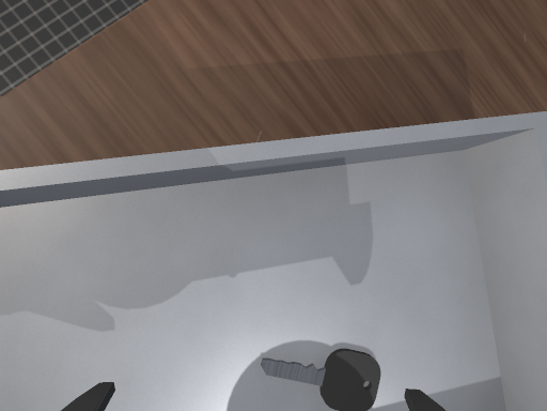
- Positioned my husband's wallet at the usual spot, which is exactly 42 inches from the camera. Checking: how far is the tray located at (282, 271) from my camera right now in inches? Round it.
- ~6 inches
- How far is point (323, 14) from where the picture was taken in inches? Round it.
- ~7 inches
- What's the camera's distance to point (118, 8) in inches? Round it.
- ~38 inches
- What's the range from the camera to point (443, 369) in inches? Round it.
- ~6 inches
